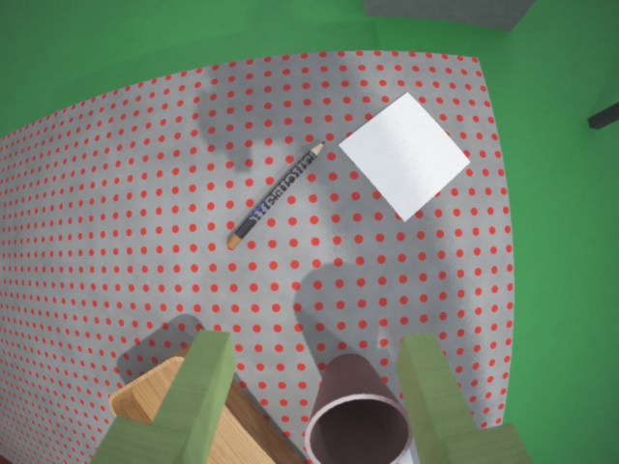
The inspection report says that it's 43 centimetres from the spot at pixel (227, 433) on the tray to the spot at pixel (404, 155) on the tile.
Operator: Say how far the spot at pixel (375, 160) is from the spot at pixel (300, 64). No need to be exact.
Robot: 17 centimetres
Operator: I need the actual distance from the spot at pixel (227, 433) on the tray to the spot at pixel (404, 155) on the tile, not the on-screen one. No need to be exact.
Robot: 43 centimetres
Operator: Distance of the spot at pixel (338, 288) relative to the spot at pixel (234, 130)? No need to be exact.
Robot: 24 centimetres
